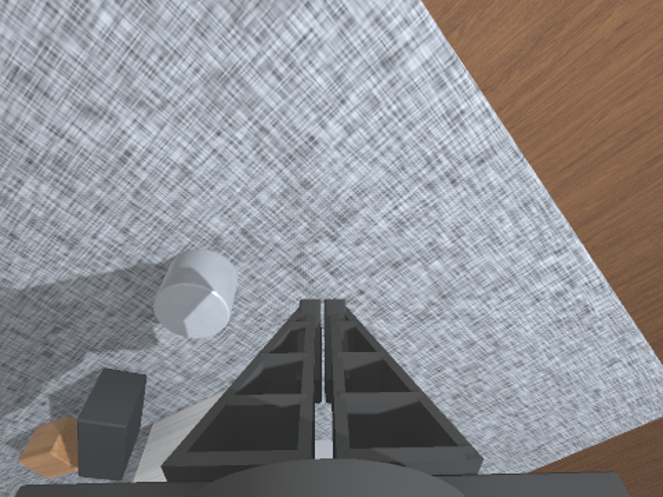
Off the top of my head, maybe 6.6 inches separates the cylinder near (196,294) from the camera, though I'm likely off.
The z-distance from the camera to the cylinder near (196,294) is 7.4 inches.
